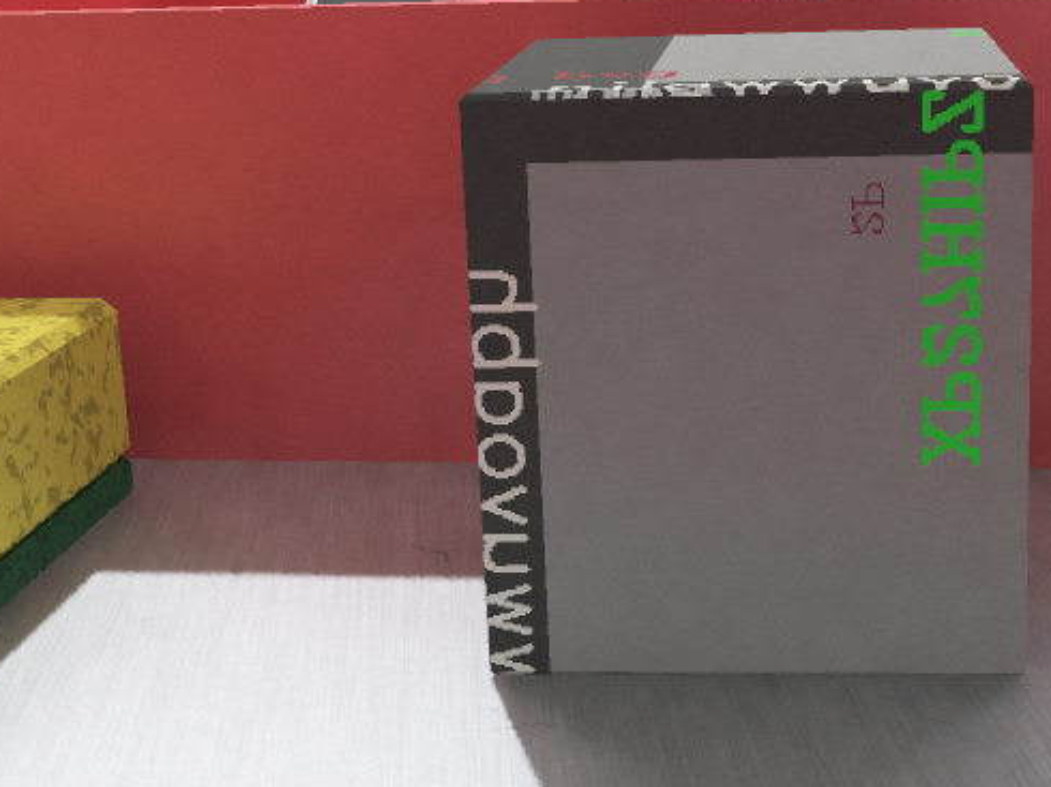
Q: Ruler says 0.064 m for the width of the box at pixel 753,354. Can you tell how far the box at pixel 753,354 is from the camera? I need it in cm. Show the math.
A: Real span = 6.4 cm, as given
Edges: (472, 352), (1028, 352)
Apparent span = 1028 - 472 = 556 px
Focal length ~ 2030 px
Depth = focal length * real span / apparent span = 2030 * 6.4 / 556 = 23.4 cm
